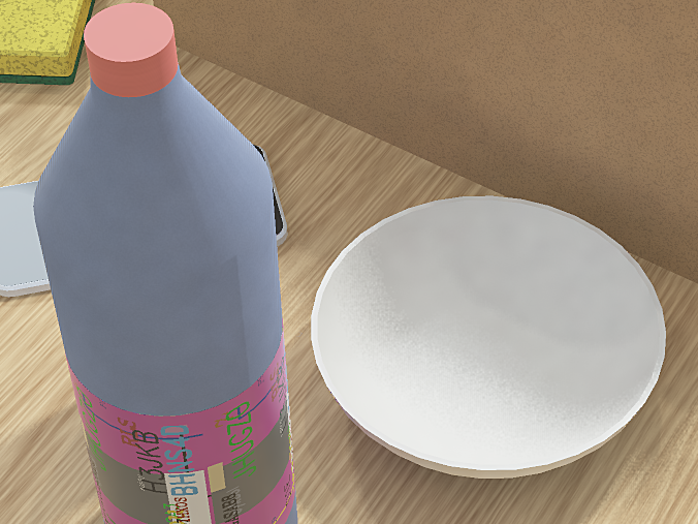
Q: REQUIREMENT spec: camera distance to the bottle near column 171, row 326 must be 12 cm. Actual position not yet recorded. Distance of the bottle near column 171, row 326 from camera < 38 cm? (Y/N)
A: N
